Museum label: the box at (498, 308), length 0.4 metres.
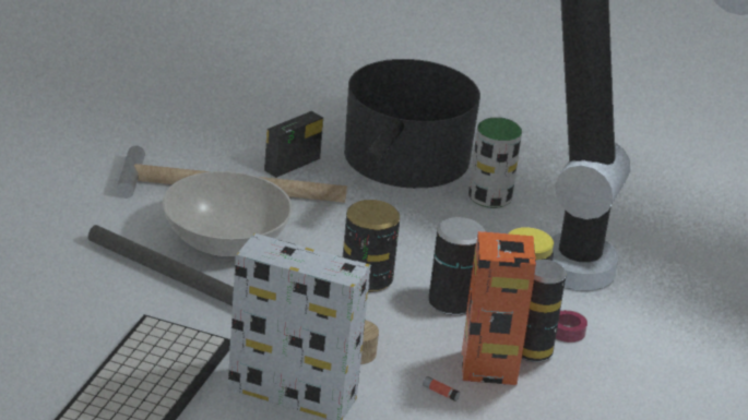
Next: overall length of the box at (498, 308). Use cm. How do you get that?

Real size = 40.0 cm (your figure)
Answer: 40.0 cm
